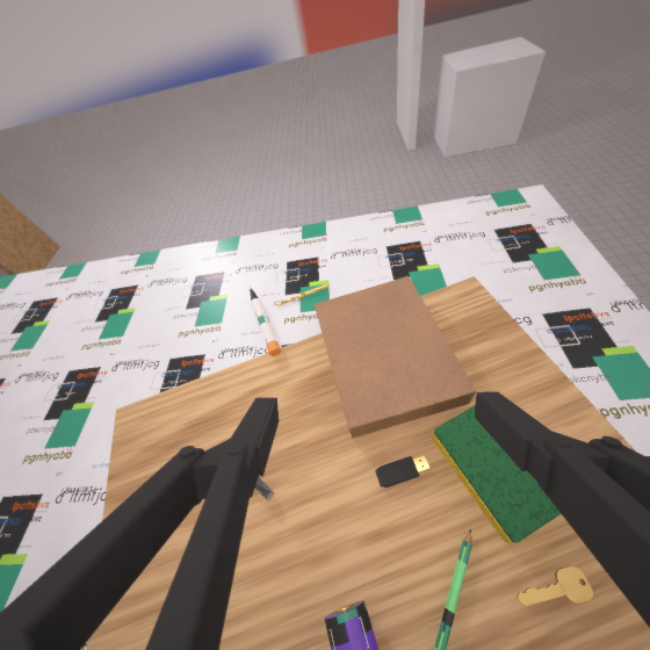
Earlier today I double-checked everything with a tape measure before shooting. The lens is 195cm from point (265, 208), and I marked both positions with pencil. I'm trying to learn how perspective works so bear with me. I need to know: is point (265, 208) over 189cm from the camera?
yes
